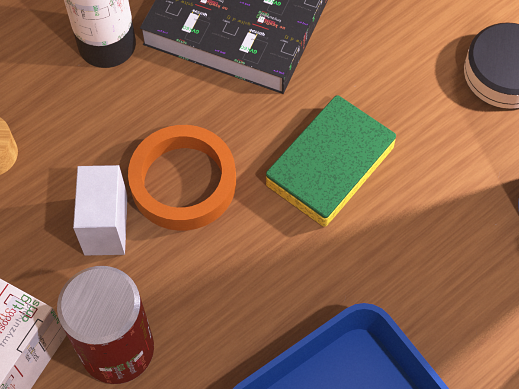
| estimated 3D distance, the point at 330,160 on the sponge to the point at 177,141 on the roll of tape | 150 millimetres |
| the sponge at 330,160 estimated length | 116 millimetres |
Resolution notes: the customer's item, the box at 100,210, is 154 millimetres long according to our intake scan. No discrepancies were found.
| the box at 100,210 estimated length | 154 millimetres |
